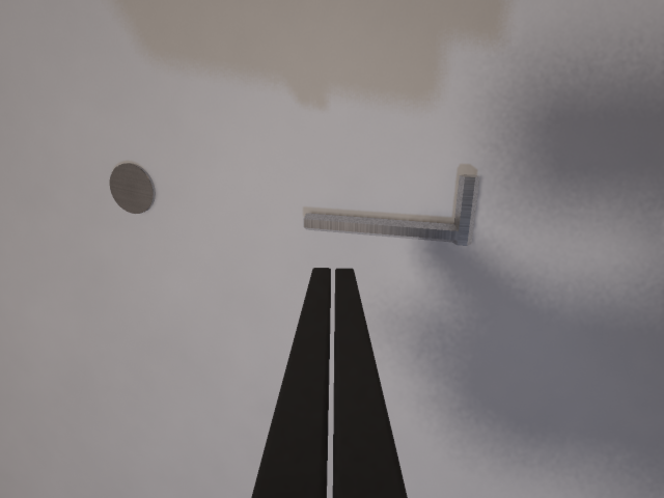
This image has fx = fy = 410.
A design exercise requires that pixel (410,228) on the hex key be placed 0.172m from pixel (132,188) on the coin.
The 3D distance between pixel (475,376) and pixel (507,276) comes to 0.05m.
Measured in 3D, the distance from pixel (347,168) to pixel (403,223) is 0.033m.
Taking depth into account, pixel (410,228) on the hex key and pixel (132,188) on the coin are 0.135m apart.
